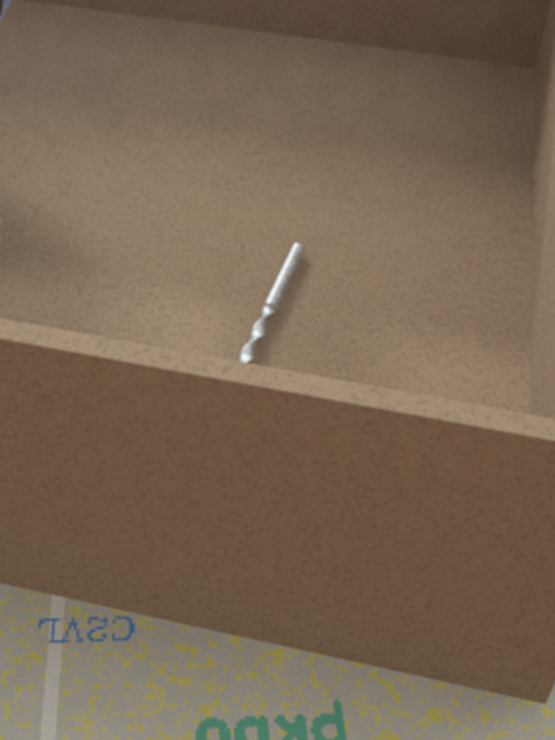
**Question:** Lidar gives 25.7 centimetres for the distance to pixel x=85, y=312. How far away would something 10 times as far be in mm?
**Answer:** 2570 millimetres

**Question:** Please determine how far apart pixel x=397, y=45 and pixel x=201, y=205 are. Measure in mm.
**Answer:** approximately 111 millimetres

